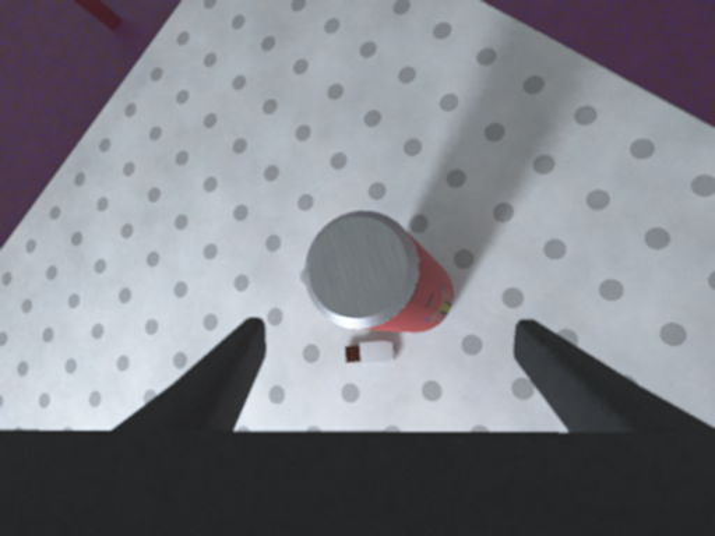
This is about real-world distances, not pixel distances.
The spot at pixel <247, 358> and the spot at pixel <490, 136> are 11 inches apart.
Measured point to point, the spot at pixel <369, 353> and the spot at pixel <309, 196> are 5 inches apart.
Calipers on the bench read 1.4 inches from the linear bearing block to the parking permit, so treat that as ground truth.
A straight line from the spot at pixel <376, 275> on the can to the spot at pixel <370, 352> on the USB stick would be 5 inches long.
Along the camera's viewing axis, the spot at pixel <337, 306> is 8 inches out.
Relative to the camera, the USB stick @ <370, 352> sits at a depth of 13 inches.
